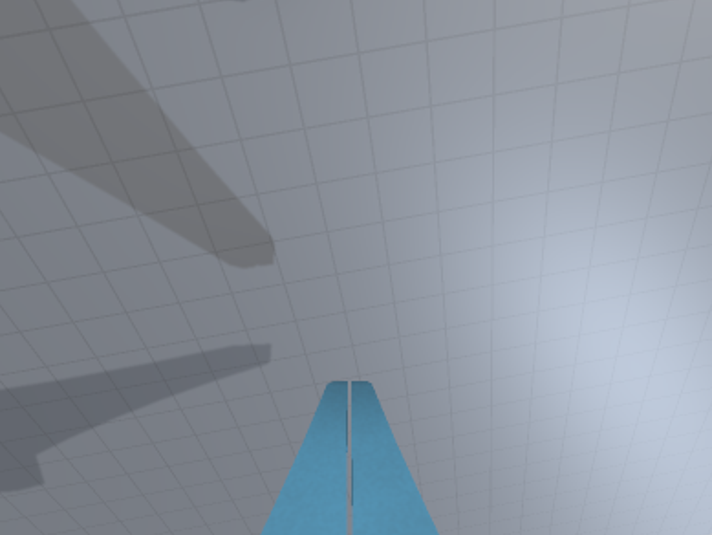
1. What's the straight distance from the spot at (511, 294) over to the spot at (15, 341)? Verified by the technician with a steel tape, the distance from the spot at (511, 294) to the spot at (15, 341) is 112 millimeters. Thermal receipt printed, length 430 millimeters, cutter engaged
112 millimeters.
